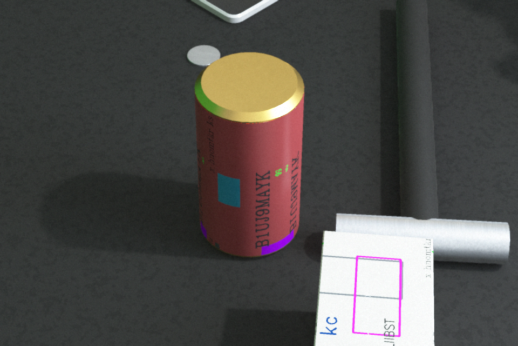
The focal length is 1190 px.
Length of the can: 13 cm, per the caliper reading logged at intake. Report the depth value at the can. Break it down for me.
Real size = 13.0 cm, as given
Opposite edges: (249, 52), (249, 257)
Size in the image = 257 - 52 = 205 px
Depth = focal length · real size / size in the image = 1190 · 13.0 / 205 = 75.5 cm
